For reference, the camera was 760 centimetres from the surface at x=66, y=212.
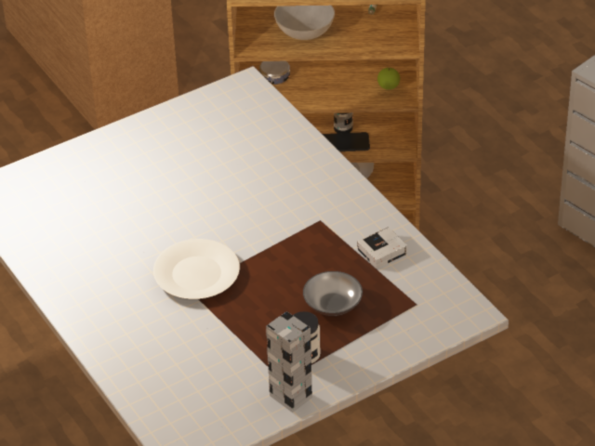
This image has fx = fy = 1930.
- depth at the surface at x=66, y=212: 760 centimetres
